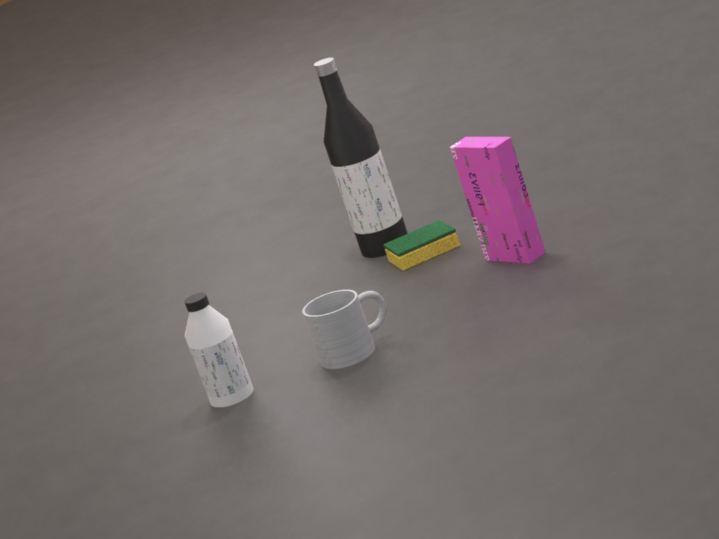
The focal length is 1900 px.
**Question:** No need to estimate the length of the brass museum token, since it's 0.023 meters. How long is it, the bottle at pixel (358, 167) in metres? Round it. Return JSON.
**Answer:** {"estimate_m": 0.3}

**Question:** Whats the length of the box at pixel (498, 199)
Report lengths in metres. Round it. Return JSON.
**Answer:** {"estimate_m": 0.2}

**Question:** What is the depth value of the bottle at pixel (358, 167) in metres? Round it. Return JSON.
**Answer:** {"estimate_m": 2.8}

